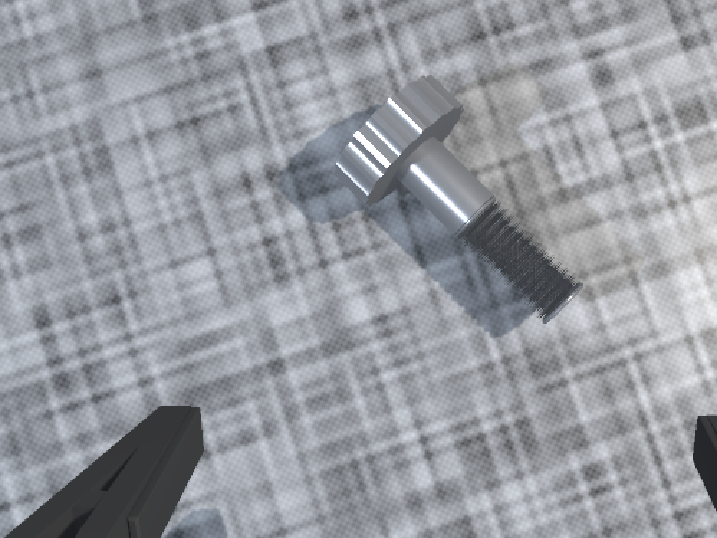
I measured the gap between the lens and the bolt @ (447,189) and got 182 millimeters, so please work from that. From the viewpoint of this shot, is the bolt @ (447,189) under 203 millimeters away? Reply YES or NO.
YES
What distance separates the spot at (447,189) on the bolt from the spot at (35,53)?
105 millimeters
